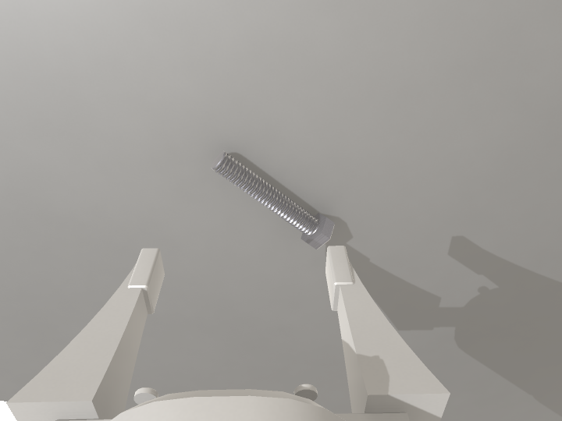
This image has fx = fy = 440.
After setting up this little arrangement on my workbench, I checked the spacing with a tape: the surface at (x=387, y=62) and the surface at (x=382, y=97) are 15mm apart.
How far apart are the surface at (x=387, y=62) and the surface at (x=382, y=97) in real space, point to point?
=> 15mm
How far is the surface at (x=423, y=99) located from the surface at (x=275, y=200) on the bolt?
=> 80mm
